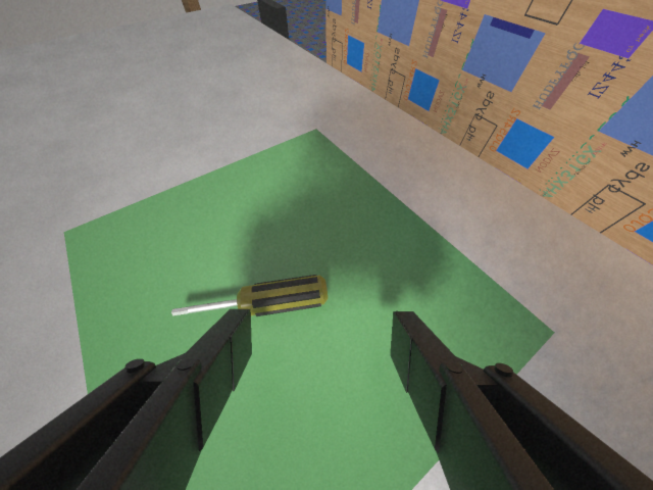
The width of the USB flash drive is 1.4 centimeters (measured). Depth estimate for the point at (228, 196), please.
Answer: It's about 22.5 centimeters away.
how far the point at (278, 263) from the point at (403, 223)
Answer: Just about 10.7 centimeters.
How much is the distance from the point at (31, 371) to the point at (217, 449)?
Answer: They're about 12.6 centimeters apart.
